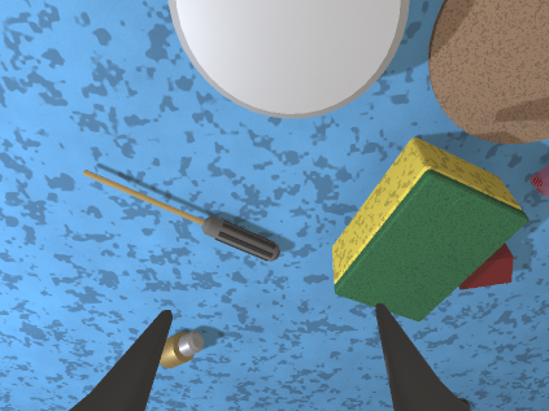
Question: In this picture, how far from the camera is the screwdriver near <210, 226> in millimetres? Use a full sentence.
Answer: The range from the camera to the screwdriver near <210, 226> is 224 millimeters.

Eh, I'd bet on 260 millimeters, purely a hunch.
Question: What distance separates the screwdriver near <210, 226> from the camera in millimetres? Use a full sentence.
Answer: The camera sees the screwdriver near <210, 226> at a depth of 224 millimeters.

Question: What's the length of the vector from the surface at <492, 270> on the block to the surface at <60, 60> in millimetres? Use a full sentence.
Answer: In the real scene, the surface at <492, 270> on the block and the surface at <60, 60> are separated by 262 millimeters, point to point.

